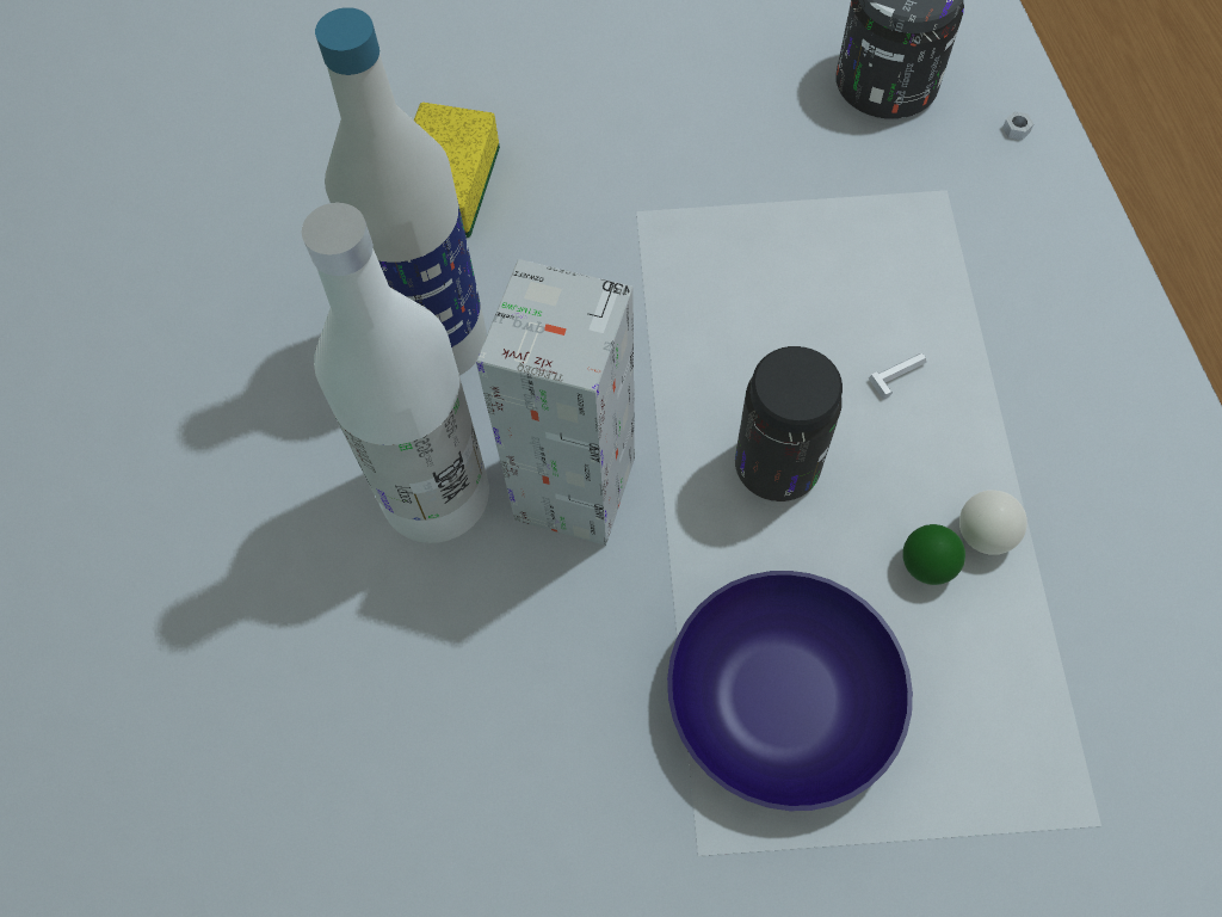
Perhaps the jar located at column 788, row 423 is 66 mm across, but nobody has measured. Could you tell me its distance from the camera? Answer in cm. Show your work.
True span ≈ 5.8 cm
Endpoints: (742, 410), (831, 437)
Span in the image = √((831 − 742)² + (437 − 410)²) = 93 px
Focal length ≈ 1170 px
Distance from the camera = focal length × true span / span in the image = 1170 × 5.8 / 93 = 73.0 cm
